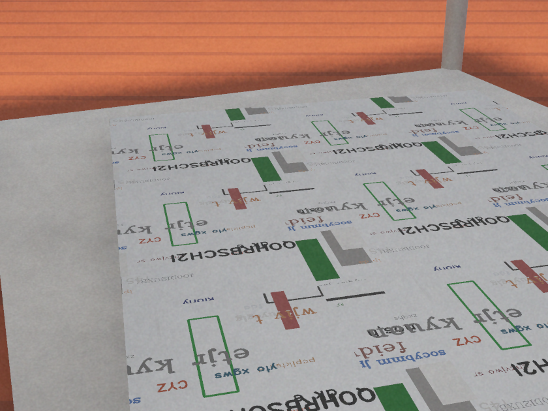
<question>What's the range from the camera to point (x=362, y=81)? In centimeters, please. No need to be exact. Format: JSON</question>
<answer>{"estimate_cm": 39}</answer>
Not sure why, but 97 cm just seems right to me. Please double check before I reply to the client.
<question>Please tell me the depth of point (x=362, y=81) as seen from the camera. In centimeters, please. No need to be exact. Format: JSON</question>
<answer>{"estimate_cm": 39}</answer>
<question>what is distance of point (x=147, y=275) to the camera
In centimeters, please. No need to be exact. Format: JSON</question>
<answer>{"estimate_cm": 19}</answer>
